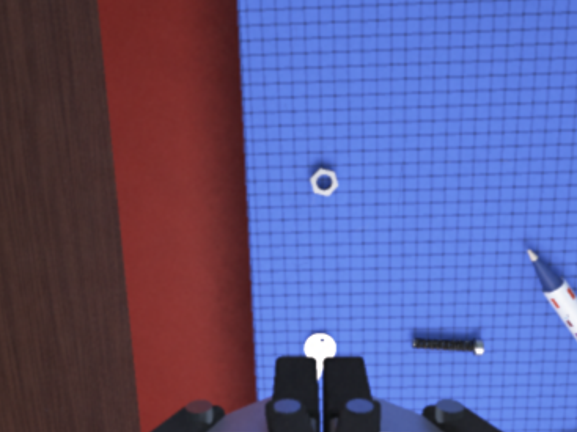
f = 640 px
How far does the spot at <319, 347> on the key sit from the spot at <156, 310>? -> Looks like 30.6 inches.
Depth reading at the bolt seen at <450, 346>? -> Somewhere near 17.1 inches.
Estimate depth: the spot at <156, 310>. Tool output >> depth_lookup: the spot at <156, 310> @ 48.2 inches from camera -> You said it's 48.2 inches.
